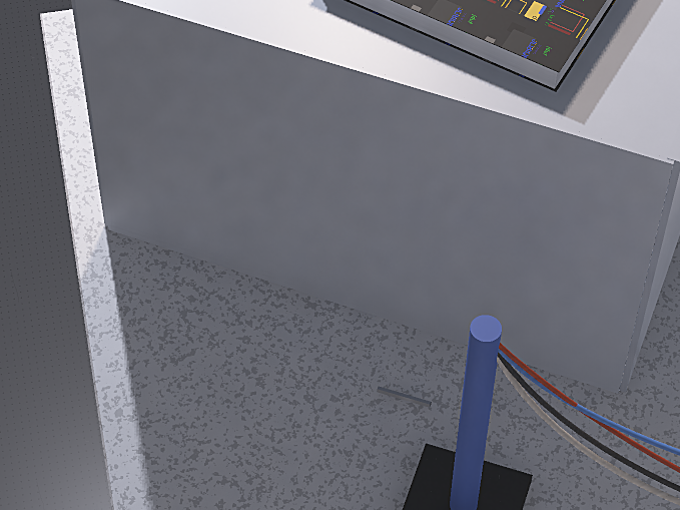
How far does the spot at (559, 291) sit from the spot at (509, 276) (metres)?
About 0.04 m
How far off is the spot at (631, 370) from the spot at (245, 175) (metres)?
About 0.36 m
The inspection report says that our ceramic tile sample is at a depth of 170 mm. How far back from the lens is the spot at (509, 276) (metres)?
About 1.66 m
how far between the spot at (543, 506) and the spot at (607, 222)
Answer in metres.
About 0.27 m
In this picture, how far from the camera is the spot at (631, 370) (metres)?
About 1.72 m
